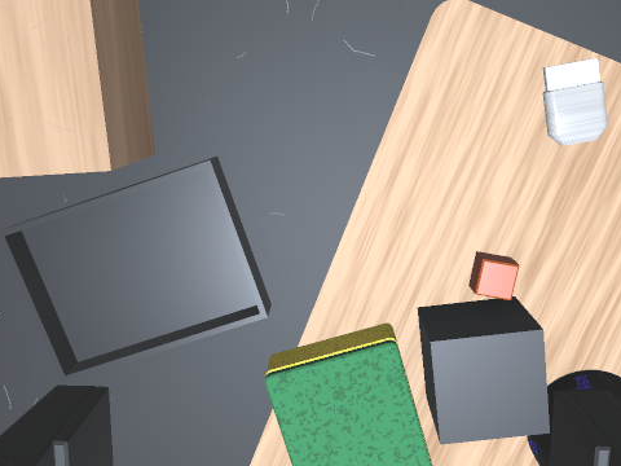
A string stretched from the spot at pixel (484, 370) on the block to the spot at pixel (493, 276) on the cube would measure 2 inches.
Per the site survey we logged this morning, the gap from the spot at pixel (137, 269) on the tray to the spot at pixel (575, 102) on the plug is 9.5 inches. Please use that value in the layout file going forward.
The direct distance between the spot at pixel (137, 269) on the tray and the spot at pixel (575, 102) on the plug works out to 9.5 inches.
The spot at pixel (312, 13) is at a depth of 13.8 inches.
